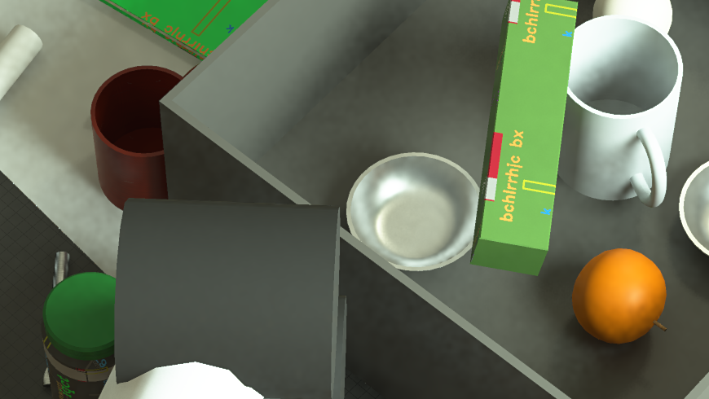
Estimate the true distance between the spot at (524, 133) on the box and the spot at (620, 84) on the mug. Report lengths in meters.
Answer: 0.18
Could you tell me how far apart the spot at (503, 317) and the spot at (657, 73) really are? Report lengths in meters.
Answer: 0.2
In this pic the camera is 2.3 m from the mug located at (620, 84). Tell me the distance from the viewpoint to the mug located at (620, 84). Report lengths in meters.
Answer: 2.3
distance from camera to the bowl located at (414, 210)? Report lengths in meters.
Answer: 2.27
